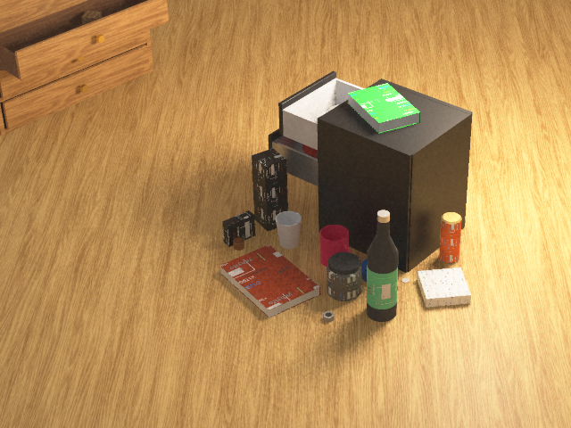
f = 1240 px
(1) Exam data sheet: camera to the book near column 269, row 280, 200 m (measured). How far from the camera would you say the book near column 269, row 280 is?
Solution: About 3.19 m, going by the photo. Is 200 m a typo?
